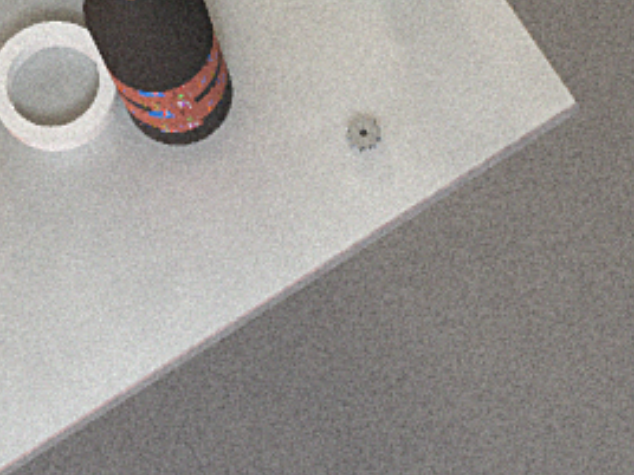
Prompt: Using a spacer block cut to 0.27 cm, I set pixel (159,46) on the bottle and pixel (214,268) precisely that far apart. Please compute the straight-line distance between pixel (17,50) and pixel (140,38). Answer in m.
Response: 0.27m

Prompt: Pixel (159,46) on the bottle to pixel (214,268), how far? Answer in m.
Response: About 0.27m, going by the photo. Is 0.27 cm a typo?

